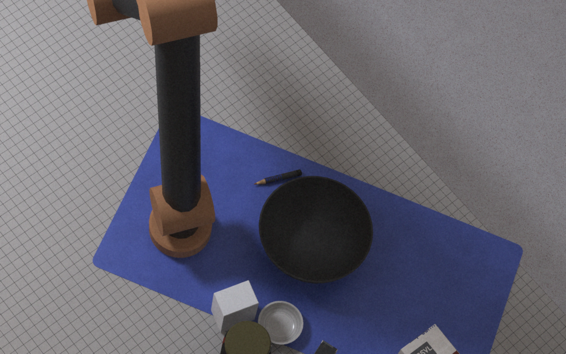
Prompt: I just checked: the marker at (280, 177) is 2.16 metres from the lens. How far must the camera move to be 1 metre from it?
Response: 1.16 metres

